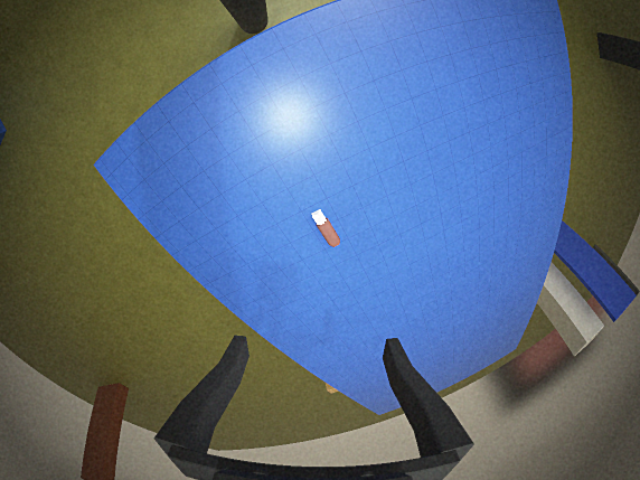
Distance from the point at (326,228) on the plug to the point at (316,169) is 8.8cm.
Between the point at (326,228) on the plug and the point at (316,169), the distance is 8.8cm.
